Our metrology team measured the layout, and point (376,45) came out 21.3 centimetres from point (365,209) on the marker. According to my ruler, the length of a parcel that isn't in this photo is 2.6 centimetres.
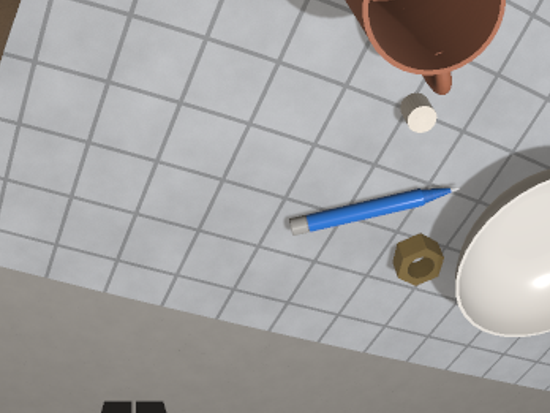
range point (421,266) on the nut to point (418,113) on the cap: 16.8 centimetres
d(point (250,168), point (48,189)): 15.9 centimetres
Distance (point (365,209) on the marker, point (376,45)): 21.3 centimetres
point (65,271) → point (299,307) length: 21.6 centimetres
